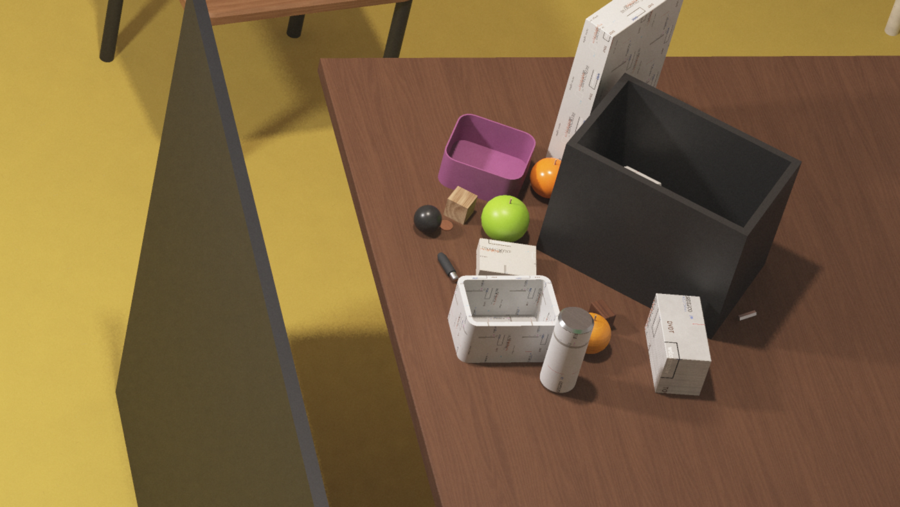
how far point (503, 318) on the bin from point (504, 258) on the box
0.1 m

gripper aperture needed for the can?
0.05 m

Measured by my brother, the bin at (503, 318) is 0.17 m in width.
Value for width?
0.17 m

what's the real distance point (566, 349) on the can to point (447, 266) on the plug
0.3 m

